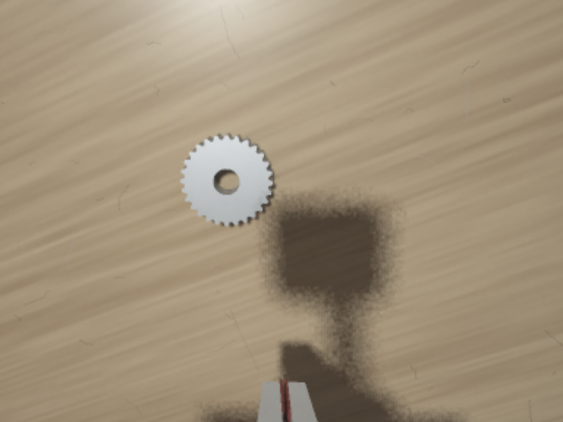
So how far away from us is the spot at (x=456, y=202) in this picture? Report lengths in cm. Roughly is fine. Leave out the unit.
18
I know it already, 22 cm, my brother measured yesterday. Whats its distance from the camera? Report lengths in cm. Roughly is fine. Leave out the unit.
22
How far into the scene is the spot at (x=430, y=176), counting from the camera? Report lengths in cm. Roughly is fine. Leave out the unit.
22
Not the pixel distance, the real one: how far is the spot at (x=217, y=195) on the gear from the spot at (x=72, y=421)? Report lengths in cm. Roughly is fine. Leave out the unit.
19
